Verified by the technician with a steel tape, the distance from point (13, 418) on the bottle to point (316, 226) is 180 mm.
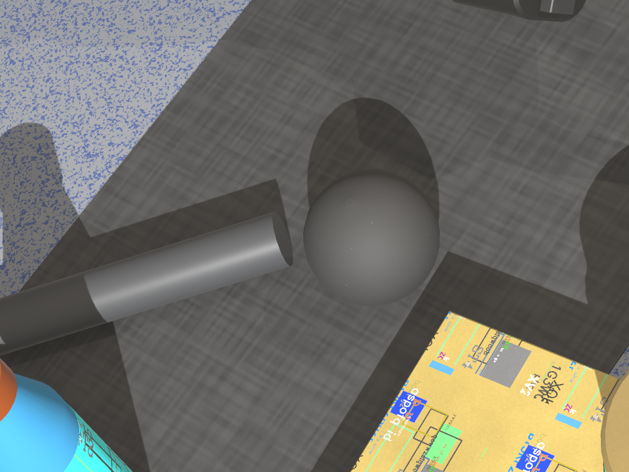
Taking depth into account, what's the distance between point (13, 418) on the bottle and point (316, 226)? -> 180 mm, going by the figure you gave.
